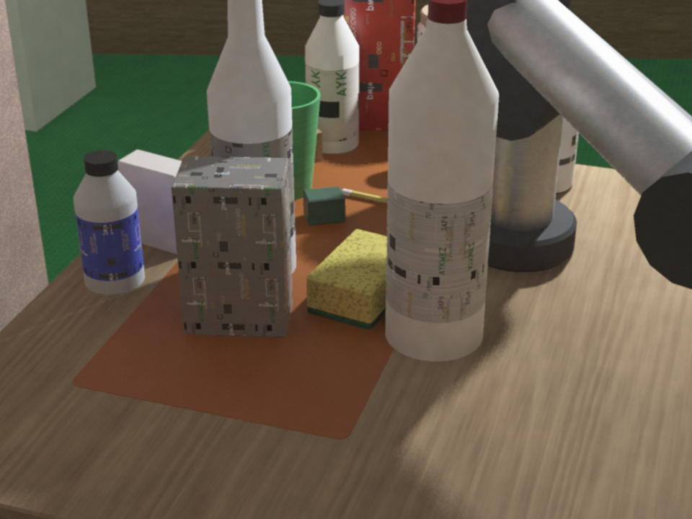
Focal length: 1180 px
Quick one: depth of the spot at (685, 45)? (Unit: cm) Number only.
403.6

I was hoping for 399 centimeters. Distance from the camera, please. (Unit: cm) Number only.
403.6

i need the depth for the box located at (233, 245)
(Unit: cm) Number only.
101.6

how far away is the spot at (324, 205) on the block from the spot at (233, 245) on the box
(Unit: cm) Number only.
23.1

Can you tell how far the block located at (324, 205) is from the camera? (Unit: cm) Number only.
123.1

